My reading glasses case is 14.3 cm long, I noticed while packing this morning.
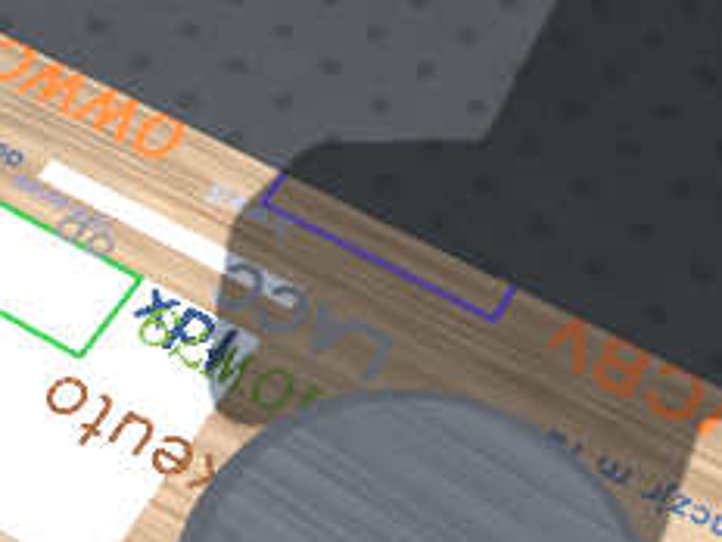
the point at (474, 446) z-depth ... 16.4 cm.
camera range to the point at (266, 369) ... 30.6 cm.
